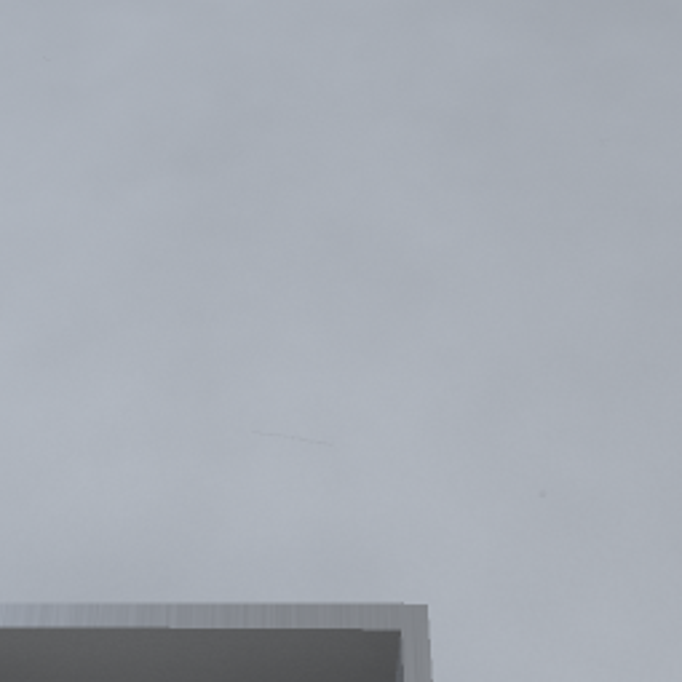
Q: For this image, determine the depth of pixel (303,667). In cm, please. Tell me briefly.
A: Seen from the camera, pixel (303,667) lies at a depth of 15.8 cm.
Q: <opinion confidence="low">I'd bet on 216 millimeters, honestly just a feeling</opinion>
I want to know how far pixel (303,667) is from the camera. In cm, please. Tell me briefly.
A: The distance between the lens and pixel (303,667) is 15.8 cm.
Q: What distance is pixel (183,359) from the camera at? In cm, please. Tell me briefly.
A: Seen from the camera, pixel (183,359) lies at a depth of 21.5 cm.
